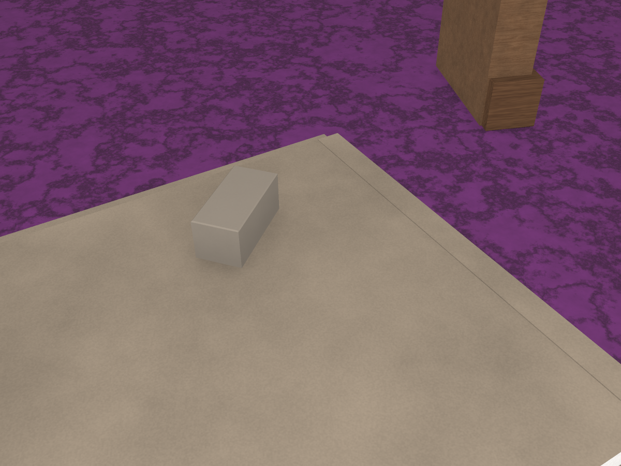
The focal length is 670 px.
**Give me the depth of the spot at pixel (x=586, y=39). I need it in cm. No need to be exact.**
342

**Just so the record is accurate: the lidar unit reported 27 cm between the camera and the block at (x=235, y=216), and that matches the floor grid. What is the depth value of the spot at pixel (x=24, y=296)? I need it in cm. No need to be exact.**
26

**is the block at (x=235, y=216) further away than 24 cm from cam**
Yes.

